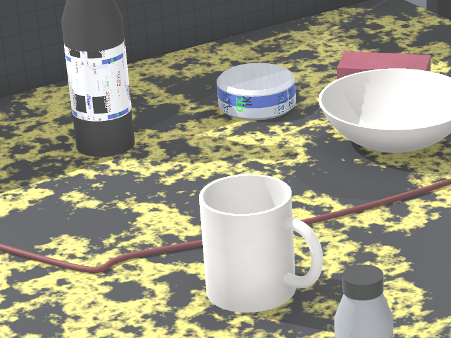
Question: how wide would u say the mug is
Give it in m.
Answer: 0.1 meters

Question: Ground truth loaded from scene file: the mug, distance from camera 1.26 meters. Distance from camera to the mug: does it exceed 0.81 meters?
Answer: Yes

